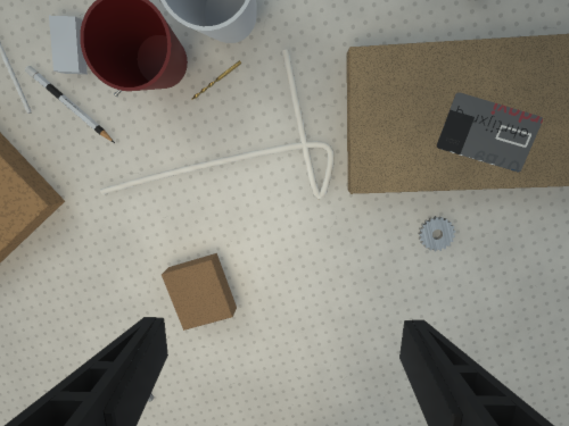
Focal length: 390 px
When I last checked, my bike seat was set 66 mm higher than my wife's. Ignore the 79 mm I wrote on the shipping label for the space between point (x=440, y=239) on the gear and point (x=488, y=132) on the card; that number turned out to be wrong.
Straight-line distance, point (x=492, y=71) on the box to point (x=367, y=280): 243 mm.
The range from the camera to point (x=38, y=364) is 488 mm.
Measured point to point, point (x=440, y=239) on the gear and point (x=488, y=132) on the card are 119 mm apart.
